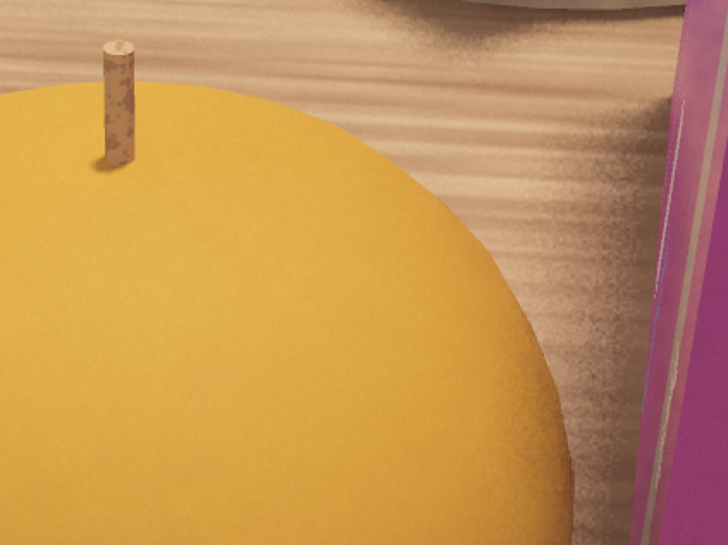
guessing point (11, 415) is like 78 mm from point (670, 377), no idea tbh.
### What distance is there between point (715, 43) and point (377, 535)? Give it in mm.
65 mm

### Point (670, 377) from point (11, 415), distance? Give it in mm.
69 mm

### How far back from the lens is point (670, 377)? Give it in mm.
212 mm

